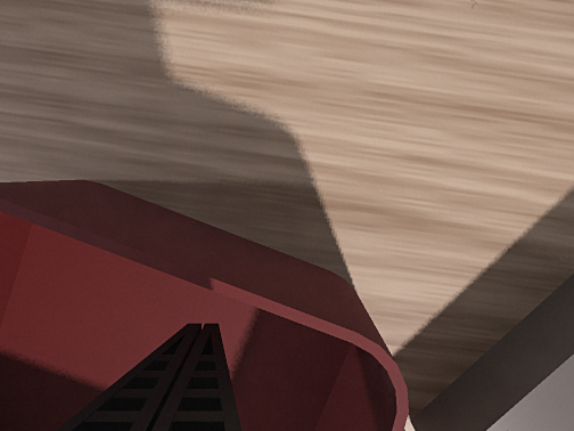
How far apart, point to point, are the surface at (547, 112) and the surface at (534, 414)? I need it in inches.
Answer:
4.3 inches
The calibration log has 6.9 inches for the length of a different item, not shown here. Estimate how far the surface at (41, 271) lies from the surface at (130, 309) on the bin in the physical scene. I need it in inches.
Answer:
1.3 inches
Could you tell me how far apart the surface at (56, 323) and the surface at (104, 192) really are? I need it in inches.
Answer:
2.1 inches
